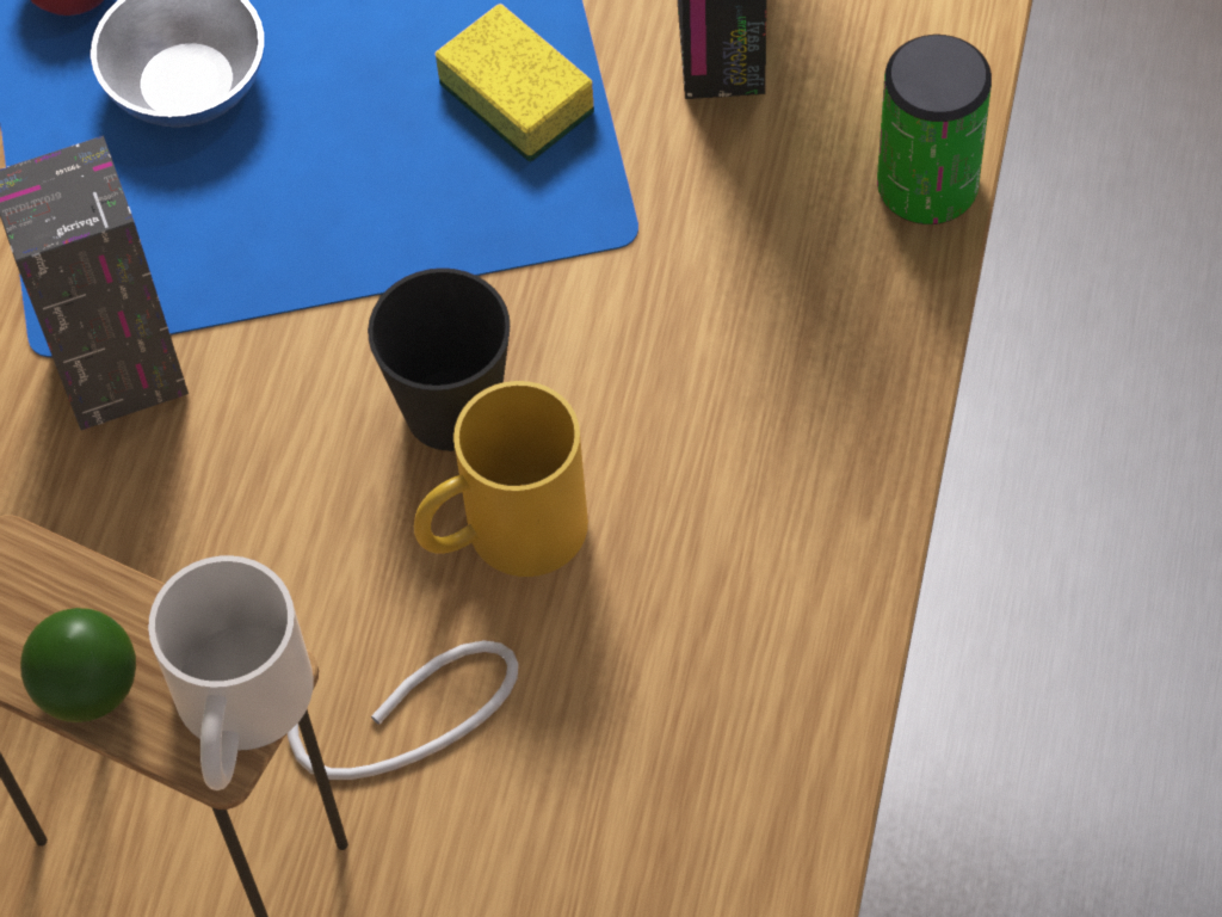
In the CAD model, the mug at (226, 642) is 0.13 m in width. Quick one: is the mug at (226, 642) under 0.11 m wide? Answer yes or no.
No
